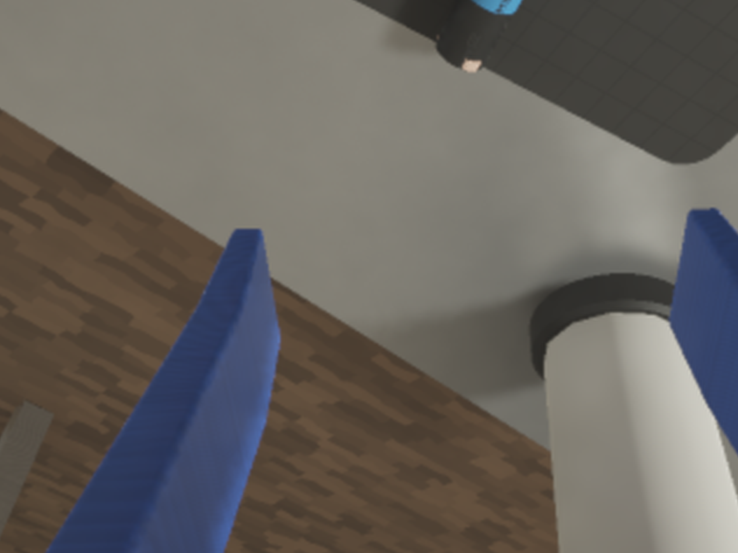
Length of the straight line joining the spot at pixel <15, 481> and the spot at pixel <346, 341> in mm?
Looks like 902 mm.
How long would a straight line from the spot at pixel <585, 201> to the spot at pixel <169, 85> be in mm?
Close to 196 mm.
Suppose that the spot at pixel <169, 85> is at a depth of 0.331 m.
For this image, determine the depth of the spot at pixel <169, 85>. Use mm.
According to the information above, 331 mm.
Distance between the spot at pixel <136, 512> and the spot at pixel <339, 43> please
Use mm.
It comes to 257 mm.
